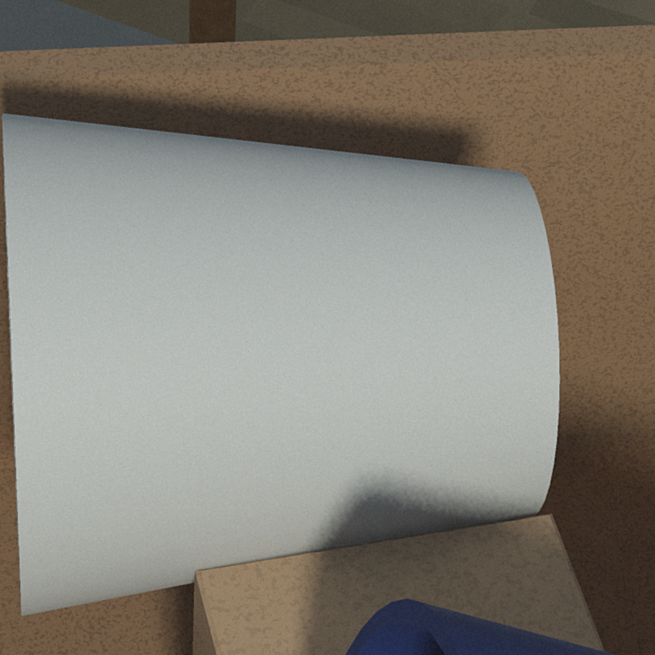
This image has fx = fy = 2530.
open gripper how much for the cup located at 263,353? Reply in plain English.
The true width of the cup located at 263,353 is 92mm.

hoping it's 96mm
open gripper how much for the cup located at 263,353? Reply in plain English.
The cup located at 263,353 has a width of 92mm.

